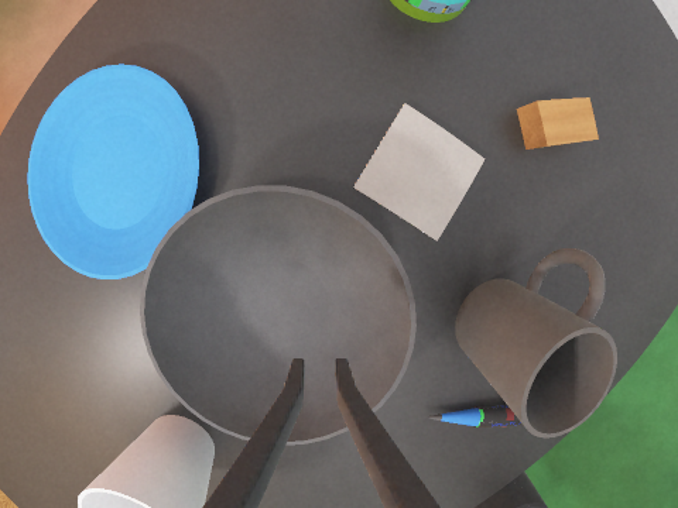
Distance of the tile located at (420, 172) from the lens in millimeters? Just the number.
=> 225
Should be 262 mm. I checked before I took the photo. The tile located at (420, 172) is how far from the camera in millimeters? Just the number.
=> 262
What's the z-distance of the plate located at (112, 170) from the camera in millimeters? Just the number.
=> 251
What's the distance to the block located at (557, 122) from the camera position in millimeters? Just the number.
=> 232
